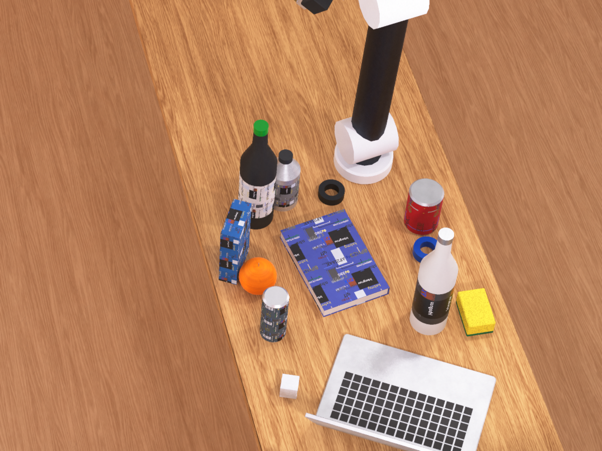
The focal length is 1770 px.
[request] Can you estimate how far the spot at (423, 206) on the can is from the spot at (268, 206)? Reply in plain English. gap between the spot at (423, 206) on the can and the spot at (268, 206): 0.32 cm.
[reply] That 0.32 cm doesn't fit this picture. I'd estimate 0.32 m.
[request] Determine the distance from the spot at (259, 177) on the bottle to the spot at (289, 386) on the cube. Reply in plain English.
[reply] 0.44 m
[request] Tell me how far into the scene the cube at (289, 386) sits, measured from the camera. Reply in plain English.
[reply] Maybe 3.48 m.
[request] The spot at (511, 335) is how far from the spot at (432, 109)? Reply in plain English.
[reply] Just about 1.4 m.
